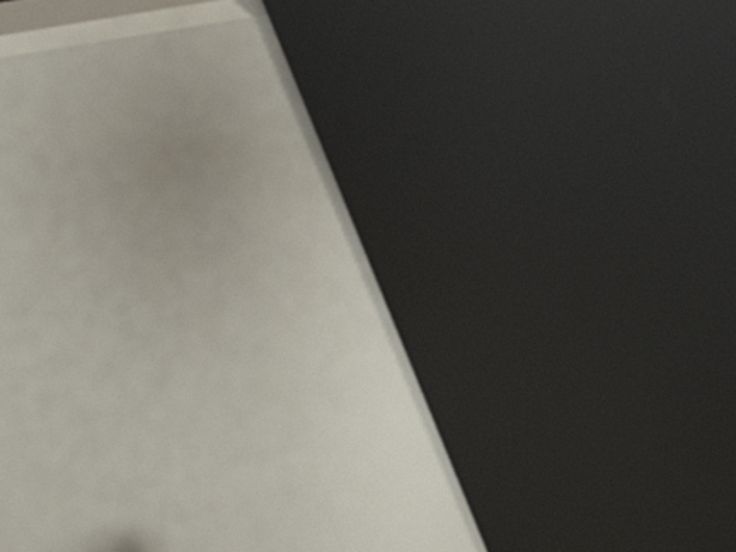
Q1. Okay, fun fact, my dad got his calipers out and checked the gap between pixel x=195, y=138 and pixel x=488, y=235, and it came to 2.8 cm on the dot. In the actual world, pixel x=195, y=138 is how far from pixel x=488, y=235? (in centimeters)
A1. 2.8 centimeters.

